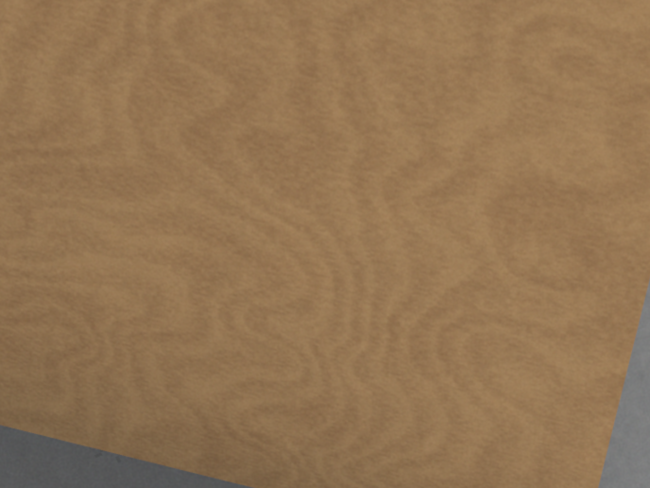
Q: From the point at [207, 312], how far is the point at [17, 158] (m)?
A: 0.039 metres
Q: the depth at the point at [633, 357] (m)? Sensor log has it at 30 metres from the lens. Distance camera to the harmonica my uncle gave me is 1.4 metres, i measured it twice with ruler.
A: Roughly 0.411 metres. The 30 metres figure must have the wrong number or unit.
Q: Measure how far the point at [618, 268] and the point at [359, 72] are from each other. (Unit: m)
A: 0.045 metres
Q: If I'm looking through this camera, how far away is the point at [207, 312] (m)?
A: 0.351 metres
